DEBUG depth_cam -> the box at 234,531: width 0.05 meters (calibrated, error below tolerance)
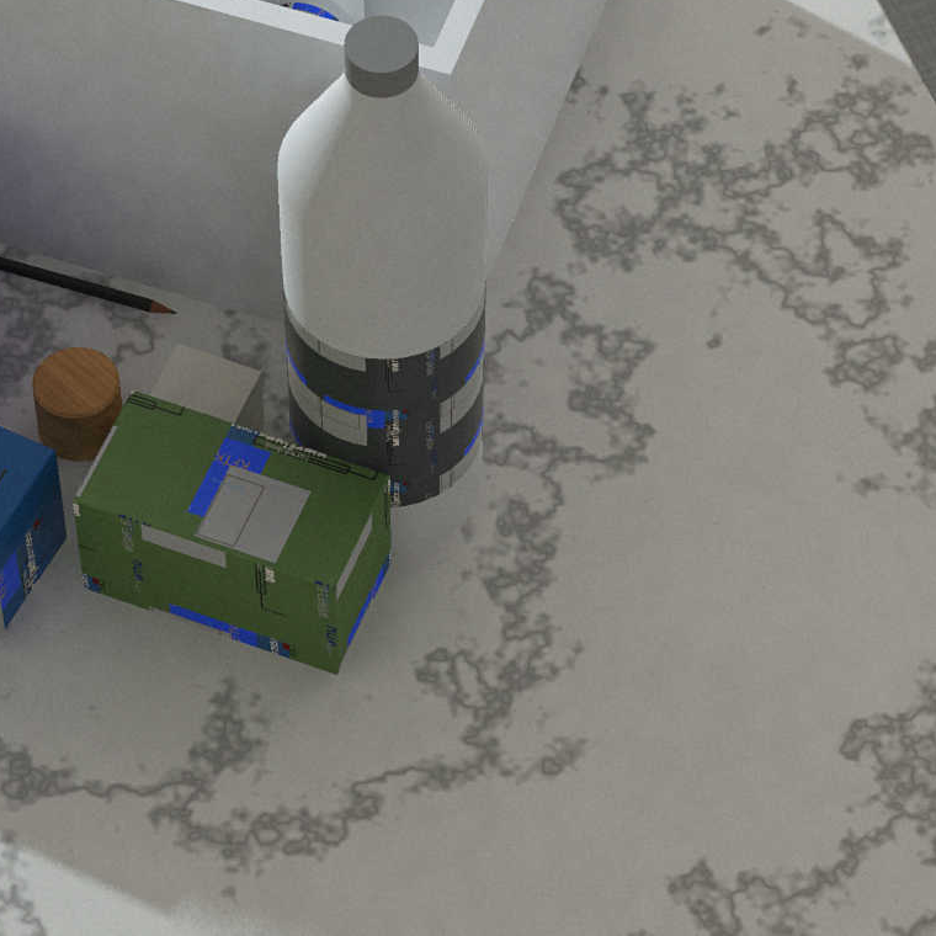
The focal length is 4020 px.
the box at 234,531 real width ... 0.05 meters
